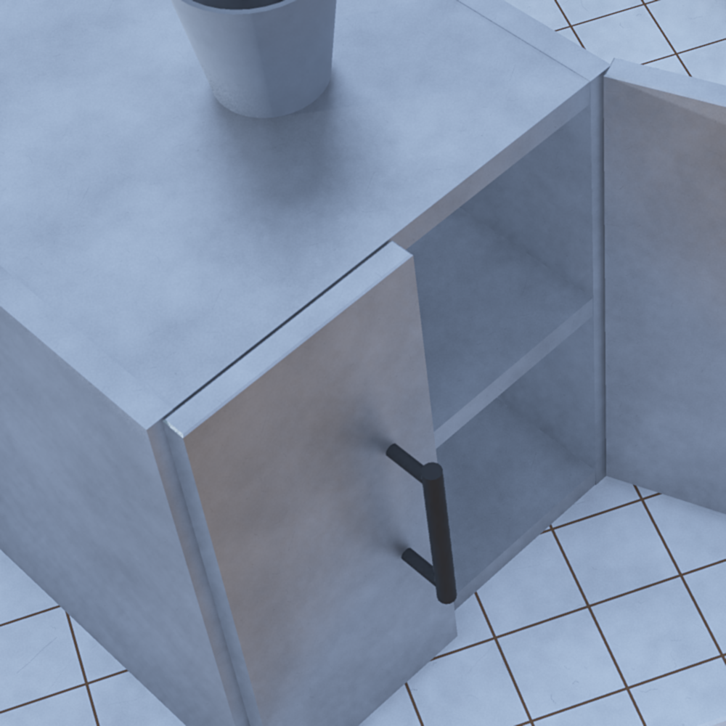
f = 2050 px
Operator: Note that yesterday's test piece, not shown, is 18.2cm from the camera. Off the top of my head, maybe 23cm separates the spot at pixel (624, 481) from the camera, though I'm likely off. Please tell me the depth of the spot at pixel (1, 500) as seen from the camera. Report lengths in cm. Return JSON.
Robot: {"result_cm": 120.3}
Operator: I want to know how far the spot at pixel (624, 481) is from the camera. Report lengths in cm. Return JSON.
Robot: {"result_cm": 127.2}
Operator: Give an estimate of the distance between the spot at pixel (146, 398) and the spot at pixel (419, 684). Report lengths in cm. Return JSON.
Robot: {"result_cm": 36.2}
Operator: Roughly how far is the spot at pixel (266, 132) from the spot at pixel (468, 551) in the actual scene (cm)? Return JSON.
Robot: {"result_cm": 34.1}
